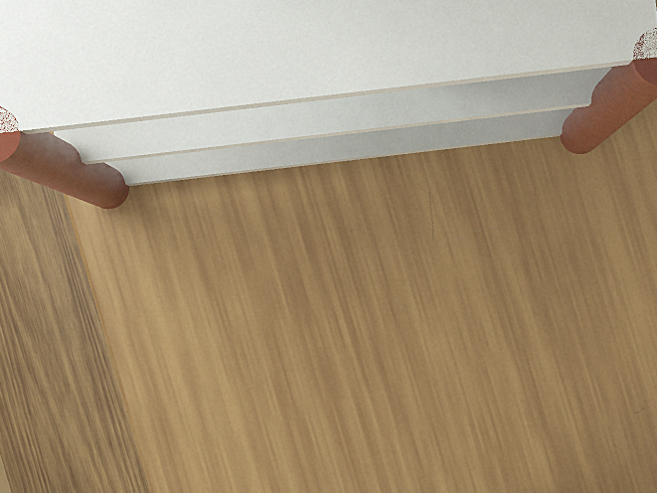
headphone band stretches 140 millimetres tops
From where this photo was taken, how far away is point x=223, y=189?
Around 1286 millimetres.
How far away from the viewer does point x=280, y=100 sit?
Approximately 904 millimetres.
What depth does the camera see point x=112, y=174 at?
1214 millimetres or so.
